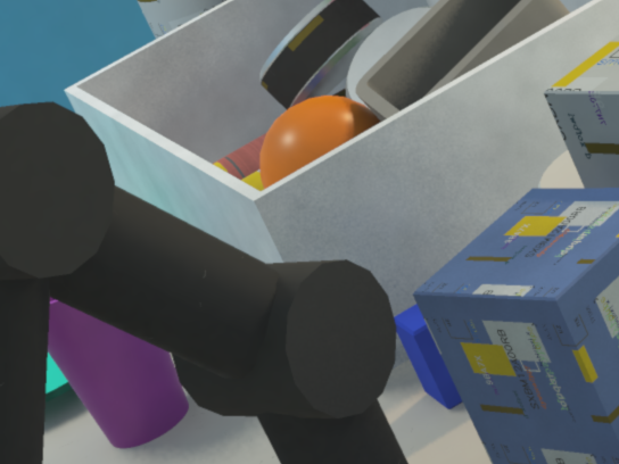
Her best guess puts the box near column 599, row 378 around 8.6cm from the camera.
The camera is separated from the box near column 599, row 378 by 73.4cm.
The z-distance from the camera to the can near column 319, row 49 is 140.6cm.
